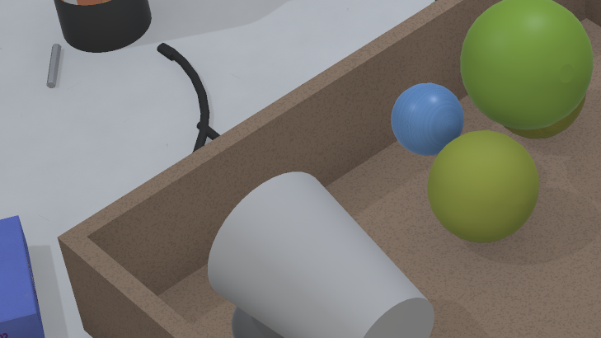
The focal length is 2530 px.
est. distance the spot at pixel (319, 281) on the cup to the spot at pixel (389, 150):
0.8 feet
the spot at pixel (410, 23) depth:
5 feet
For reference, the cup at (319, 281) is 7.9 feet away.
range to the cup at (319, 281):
7.9 feet
